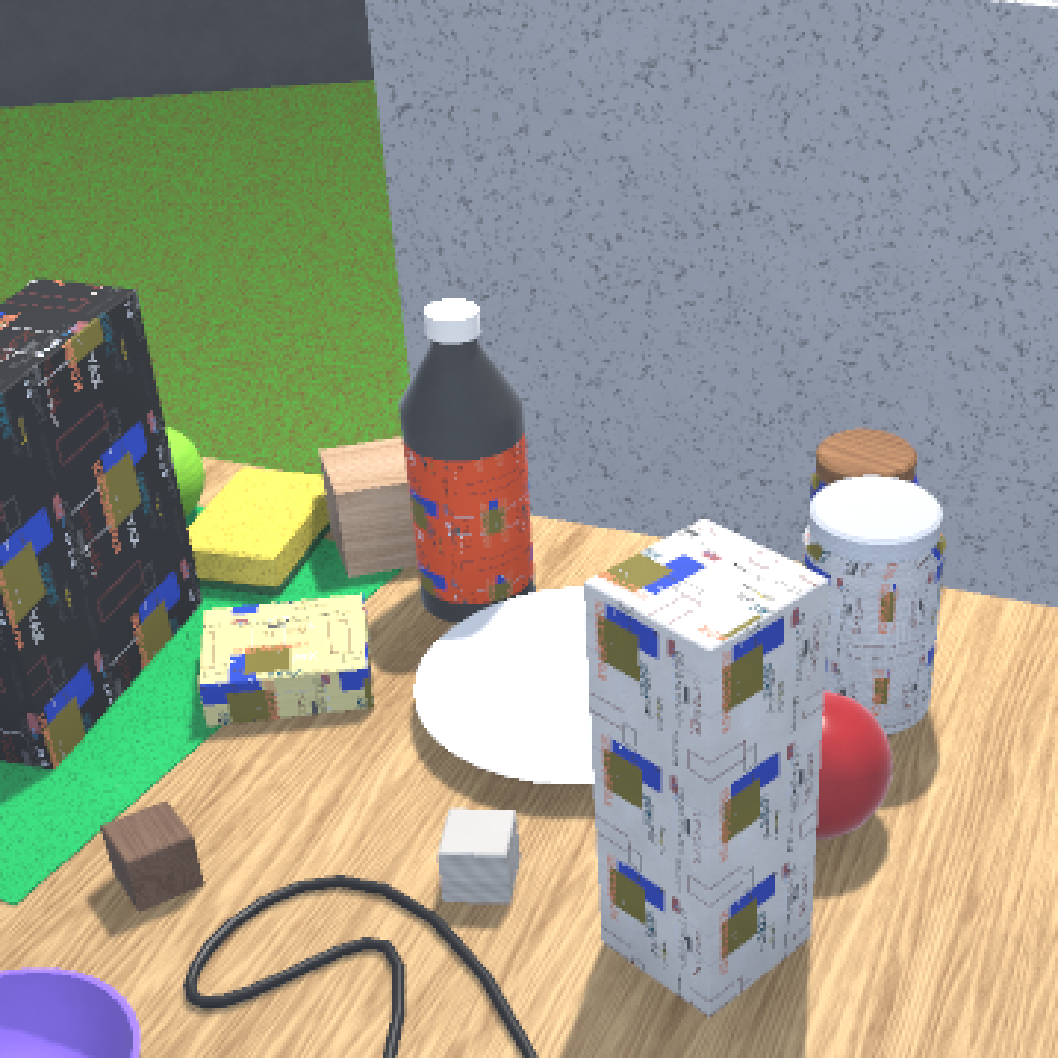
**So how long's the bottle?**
About 181 mm

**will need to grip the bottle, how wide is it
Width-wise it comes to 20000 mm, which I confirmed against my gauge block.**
That 20000 mm doesn't fit this picture. I'd estimate 66 mm.

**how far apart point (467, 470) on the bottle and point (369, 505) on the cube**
About 106 mm

